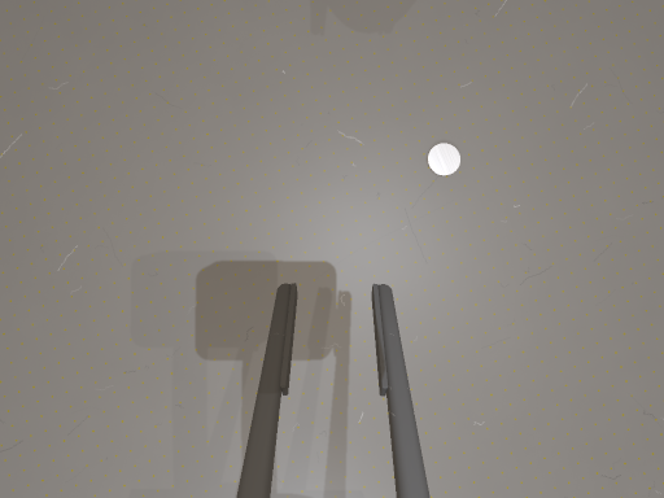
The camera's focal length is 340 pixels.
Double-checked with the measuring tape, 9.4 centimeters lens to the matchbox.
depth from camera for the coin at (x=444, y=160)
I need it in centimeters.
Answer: 22.8
